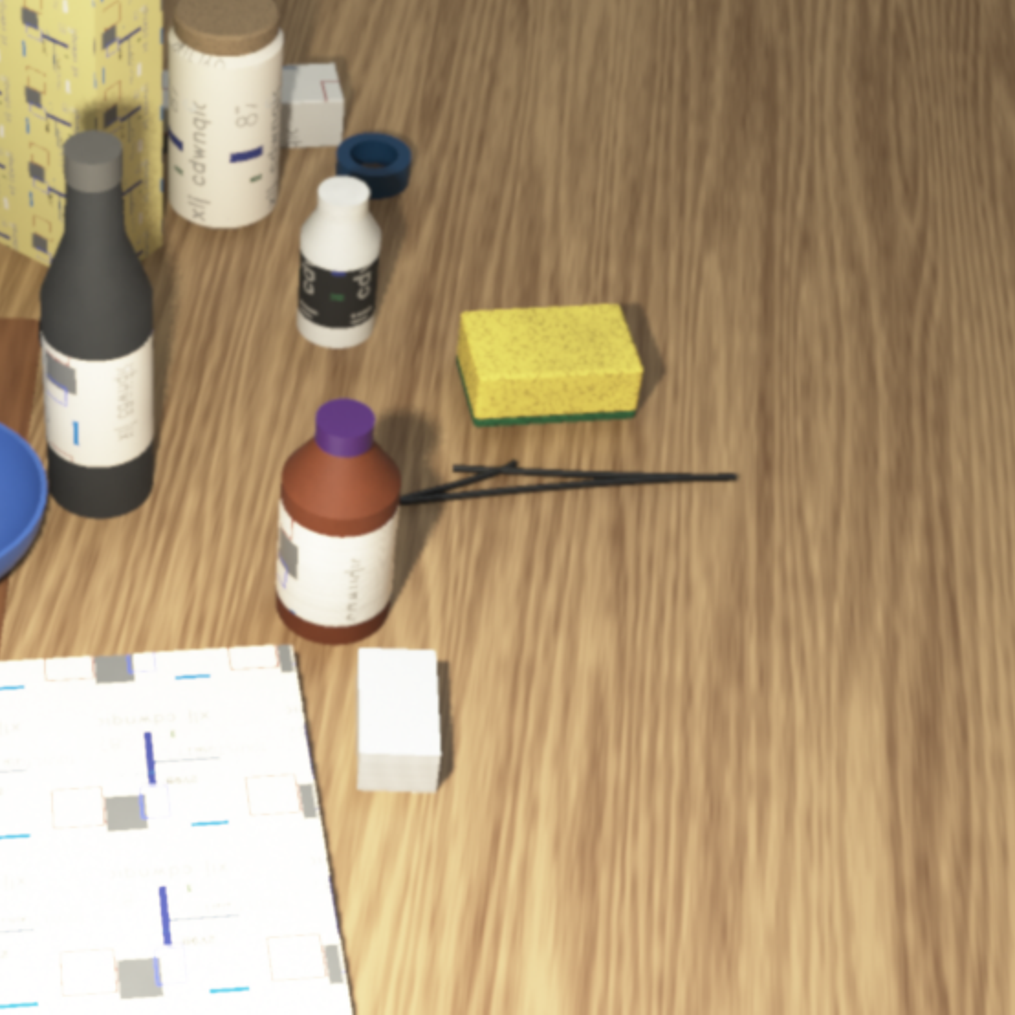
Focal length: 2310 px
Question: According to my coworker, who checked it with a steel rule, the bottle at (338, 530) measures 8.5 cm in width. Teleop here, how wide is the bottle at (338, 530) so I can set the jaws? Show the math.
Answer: True span: about 8.5 cm (as stated)
No estimate is needed, so the answer is 8.5 cm.
